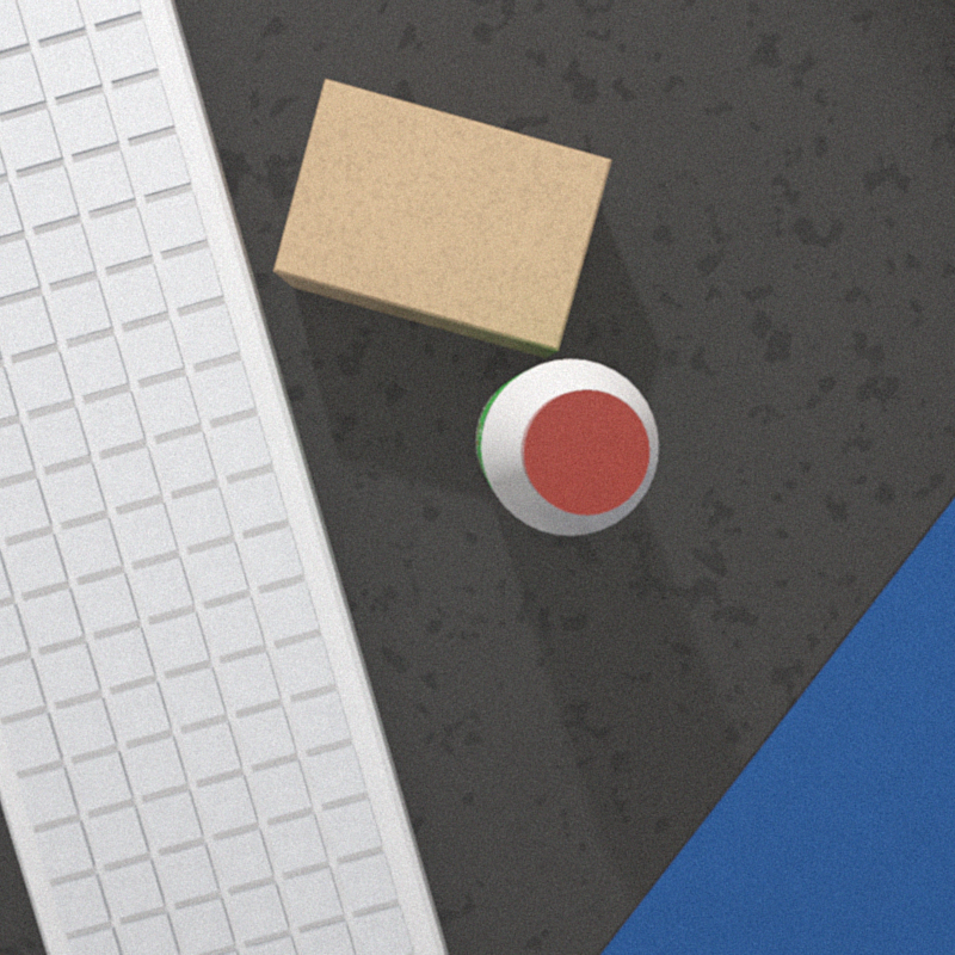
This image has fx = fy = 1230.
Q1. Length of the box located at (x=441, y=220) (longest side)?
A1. About 89 millimeters

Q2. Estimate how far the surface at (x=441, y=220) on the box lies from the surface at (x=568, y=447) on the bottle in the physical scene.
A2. About 110 millimeters

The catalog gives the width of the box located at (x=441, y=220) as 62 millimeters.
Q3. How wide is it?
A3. 62 millimeters

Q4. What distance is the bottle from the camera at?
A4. About 290 millimeters

